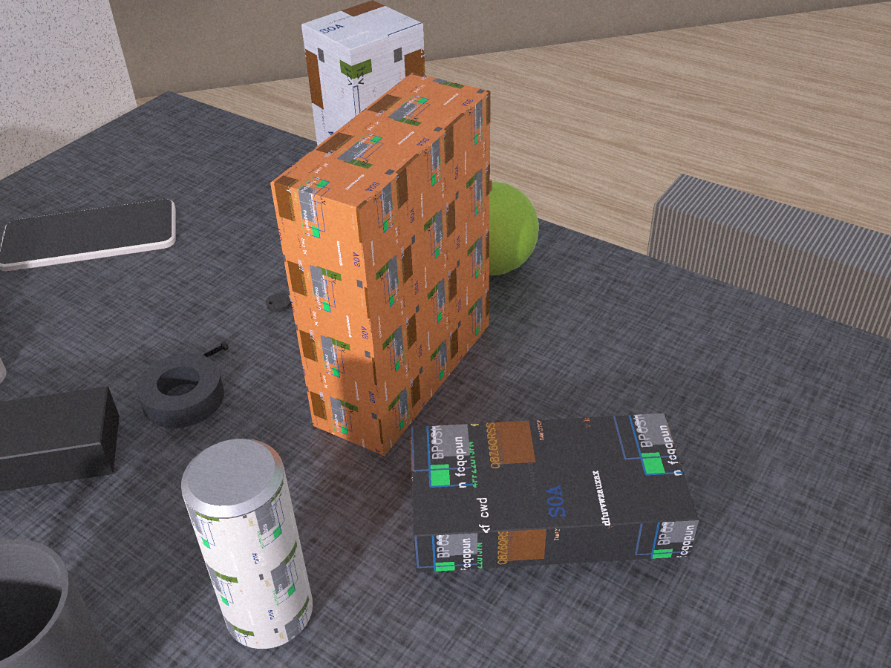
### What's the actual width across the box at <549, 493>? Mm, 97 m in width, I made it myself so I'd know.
About 97 mm, going by the photo. Is 97 m a typo?

